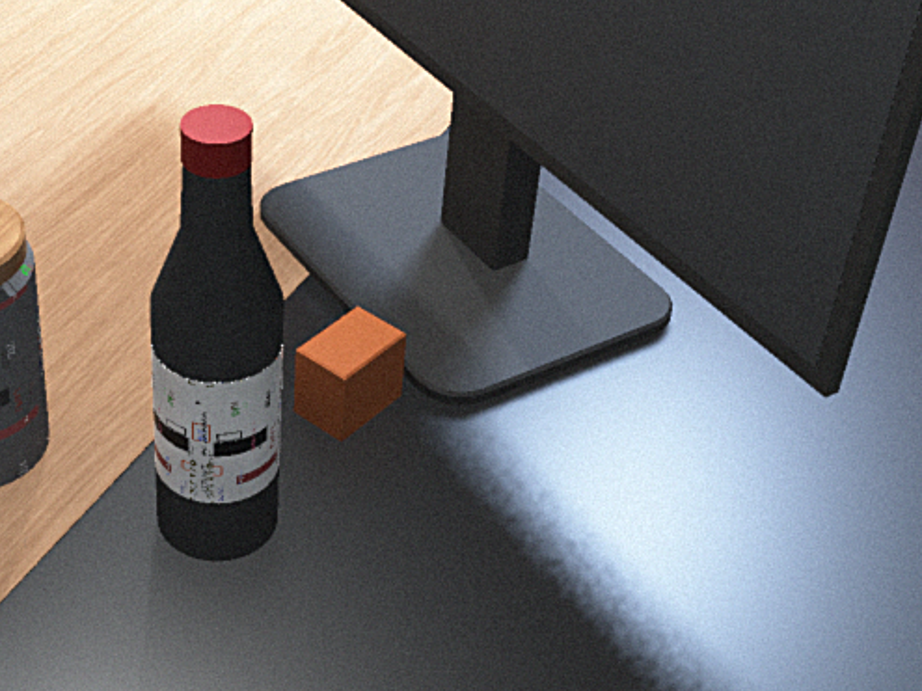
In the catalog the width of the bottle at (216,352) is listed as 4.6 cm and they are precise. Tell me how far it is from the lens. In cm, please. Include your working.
Real size ≈ 4.6 cm (your figure)
Edges: (151, 332), (282, 332)
Apparent size = 282 − 151 = 131 px
Focal length ≈ 1620 px
Distance from the camera = focal length × real size / apparent size = 1620 × 4.6 / 131 = 56.9 cm
